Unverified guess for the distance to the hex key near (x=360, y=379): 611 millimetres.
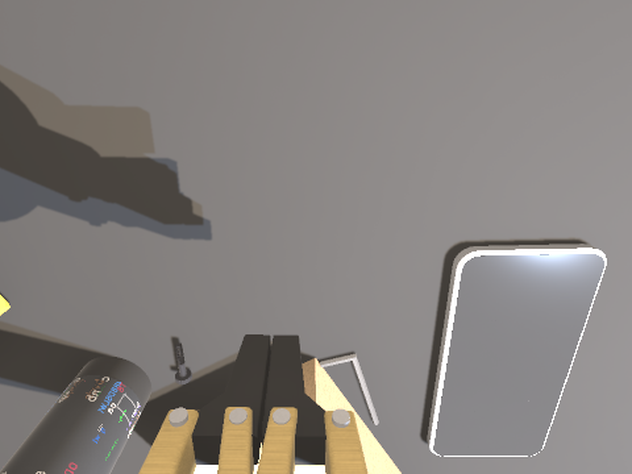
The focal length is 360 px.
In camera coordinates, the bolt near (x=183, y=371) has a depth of 209 millimetres.
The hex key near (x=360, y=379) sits 215 millimetres from the camera.
